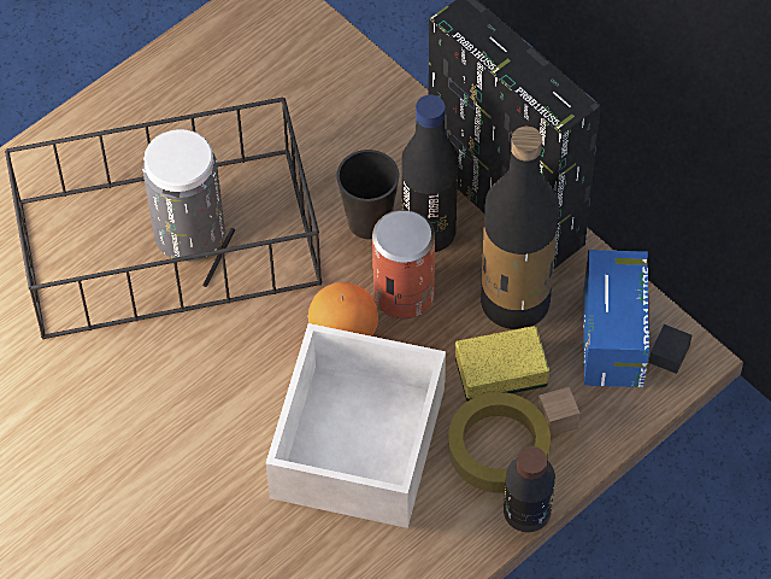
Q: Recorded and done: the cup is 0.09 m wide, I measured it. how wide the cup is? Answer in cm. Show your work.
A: Real size ≈ 9.0 cm, as given
Answer: 9.0 cm
